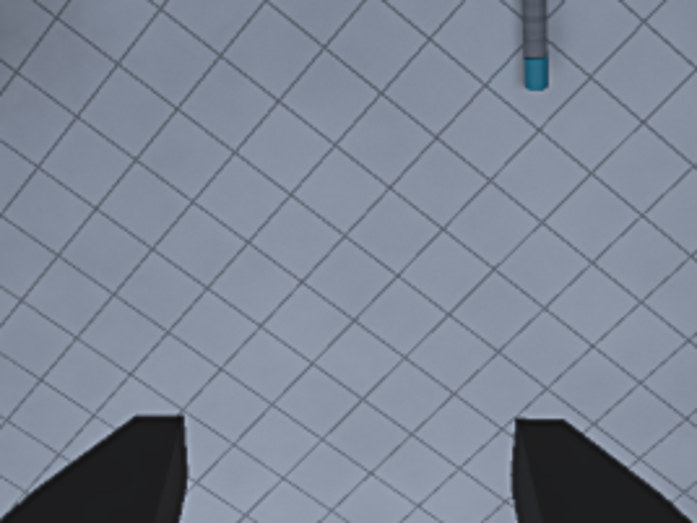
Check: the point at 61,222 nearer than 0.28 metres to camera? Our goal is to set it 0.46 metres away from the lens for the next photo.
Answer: nope
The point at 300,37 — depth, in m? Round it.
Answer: The point at 300,37 is at a depth of 0.39 metres.
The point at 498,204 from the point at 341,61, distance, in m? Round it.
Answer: Measured in 3D, the distance from the point at 498,204 to the point at 341,61 is 0.09 metres.
